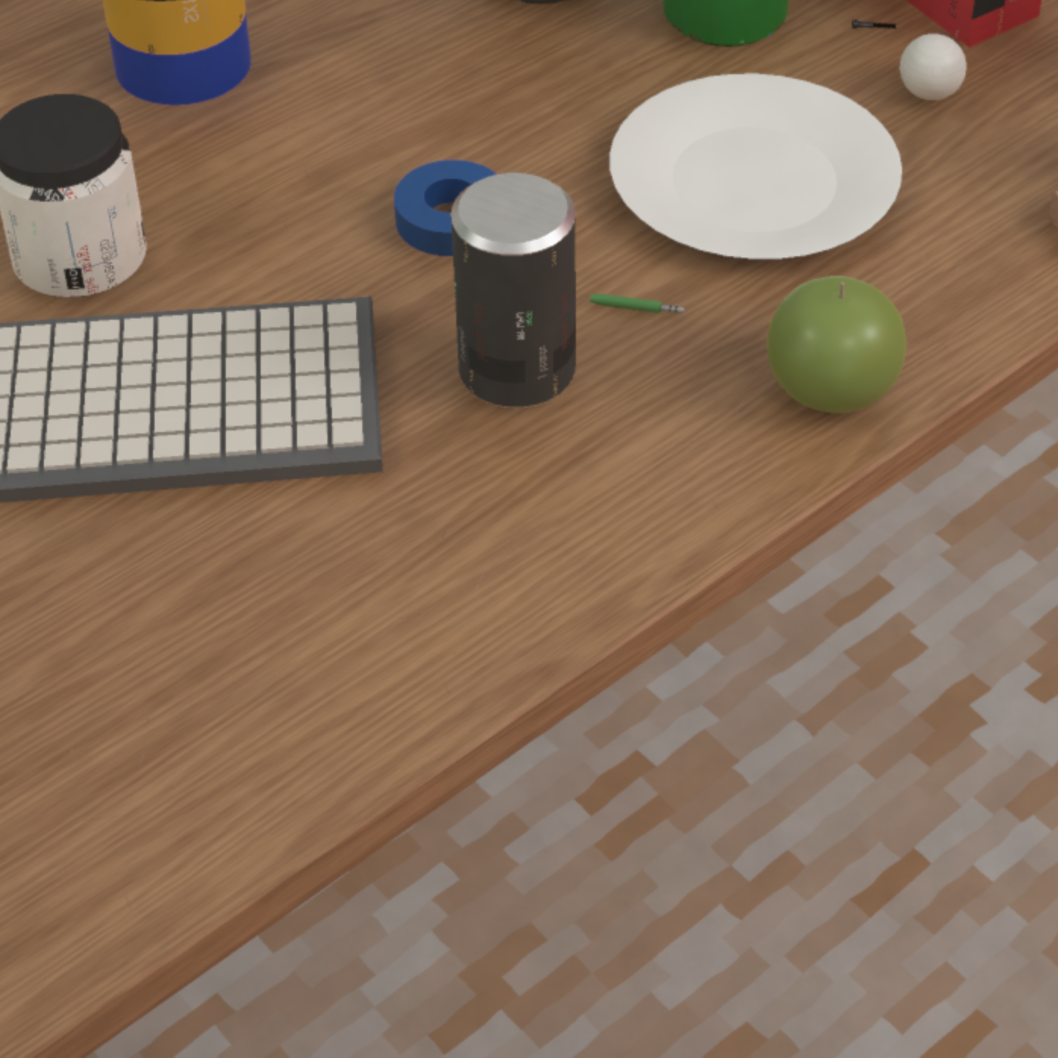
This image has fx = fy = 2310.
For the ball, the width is 4 centimetres.
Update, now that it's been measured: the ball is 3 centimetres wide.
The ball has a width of 3 centimetres.
